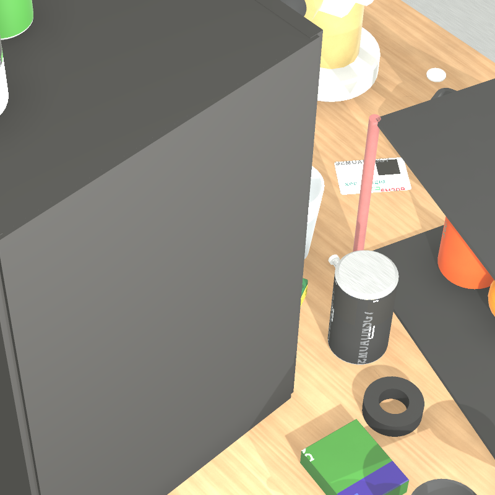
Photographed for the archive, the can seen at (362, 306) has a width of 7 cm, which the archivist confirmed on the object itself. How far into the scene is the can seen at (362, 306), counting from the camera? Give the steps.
True size = 7.0 cm (from the question)
Opposite edges: (332, 303), (392, 311)
Size in pixels = √((392 − 332)² + (311 − 303)²) = 61 px
Focal length ≈ 1420 px
Distance from the camera = focal length × true size / size in pixels = 1420 × 7.0 / 61 = 163.0 cm
